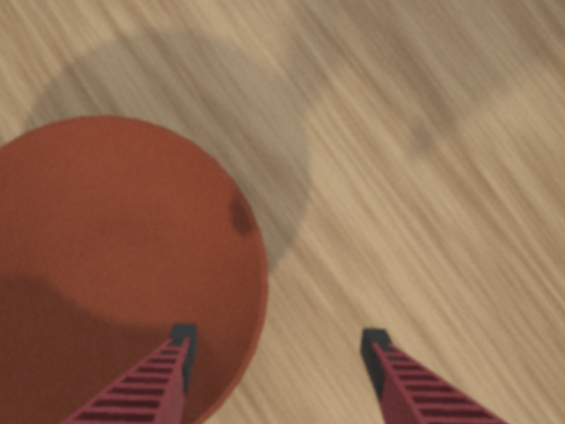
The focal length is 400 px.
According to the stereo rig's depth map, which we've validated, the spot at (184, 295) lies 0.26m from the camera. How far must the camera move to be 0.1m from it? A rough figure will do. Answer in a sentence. That comes to 0.16m.
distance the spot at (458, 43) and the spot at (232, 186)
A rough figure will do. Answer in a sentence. I get 0.21m.
